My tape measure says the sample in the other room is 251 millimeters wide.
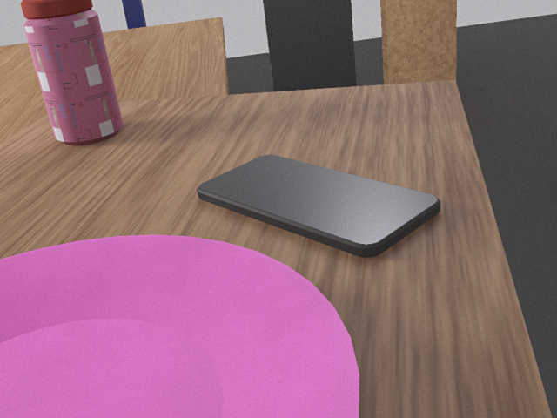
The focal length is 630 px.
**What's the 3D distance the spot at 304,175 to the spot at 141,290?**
I'd say 159 millimeters.

